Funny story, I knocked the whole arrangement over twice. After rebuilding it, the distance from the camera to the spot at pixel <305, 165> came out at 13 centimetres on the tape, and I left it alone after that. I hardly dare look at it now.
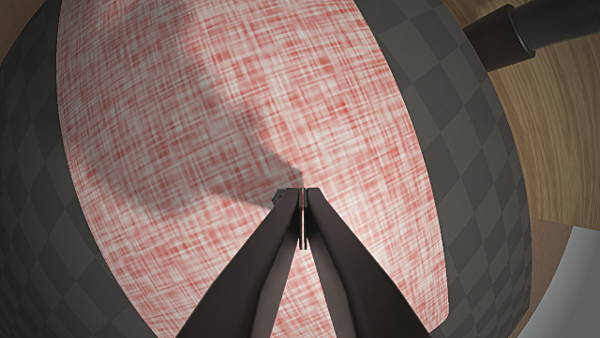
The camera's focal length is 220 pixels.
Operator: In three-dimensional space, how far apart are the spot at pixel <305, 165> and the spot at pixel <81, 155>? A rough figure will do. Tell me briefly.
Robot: 16 centimetres
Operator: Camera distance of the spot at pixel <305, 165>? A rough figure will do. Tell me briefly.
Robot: From what you told me, 13 centimetres.
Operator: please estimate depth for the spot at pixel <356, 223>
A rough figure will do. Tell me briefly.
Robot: 14 centimetres from the camera.
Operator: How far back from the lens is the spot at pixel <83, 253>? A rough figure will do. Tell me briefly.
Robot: 10 centimetres from the camera.
